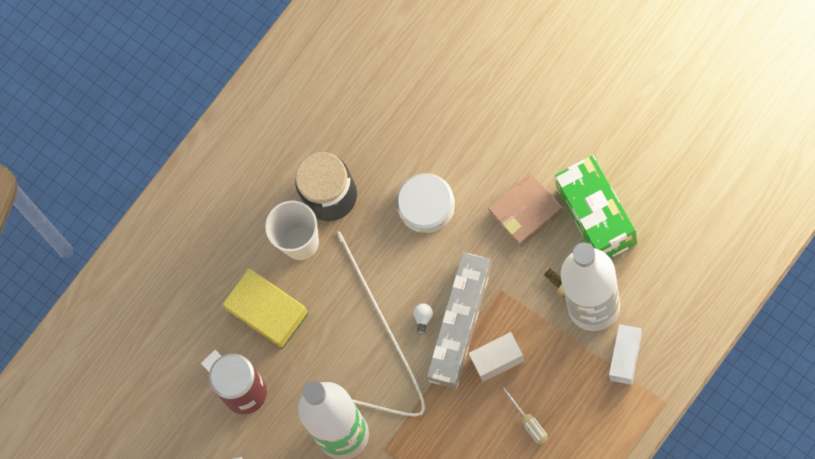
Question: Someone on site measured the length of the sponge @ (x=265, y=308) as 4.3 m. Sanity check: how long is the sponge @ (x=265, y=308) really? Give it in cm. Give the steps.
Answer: 4.3 m can't be right, so I'll go by the picture.
Distance from the camera ~ 395.2 cm
Endpoints: (235, 287), (296, 330)
Size in pixels = sqrt((296 - 235)**2 + (330 - 287)**2) = 75 px
Focal length ~ 2690 px
Physical size = distance from the camera * size in pixels / focal length = 395.2 * 75 / 2690 = 11.0 cm
